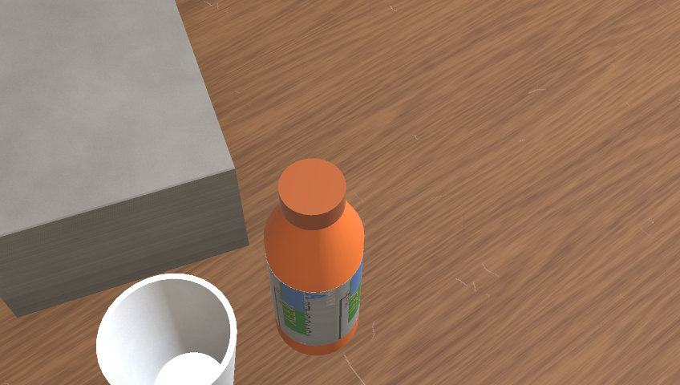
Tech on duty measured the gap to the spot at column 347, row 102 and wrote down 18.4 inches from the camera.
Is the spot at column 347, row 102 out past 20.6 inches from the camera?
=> no
